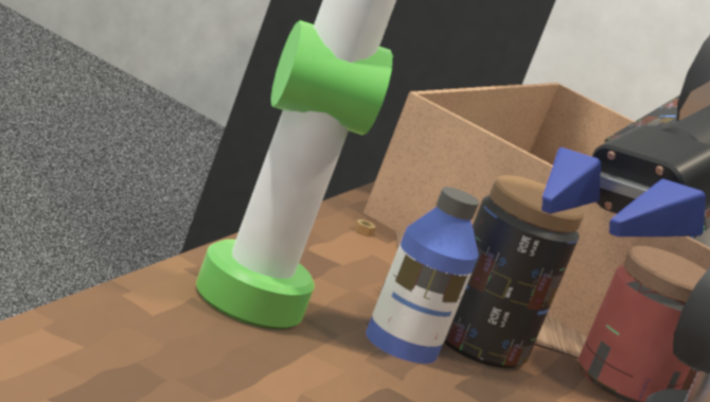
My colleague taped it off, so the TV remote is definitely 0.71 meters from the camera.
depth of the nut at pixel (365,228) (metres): 1.8
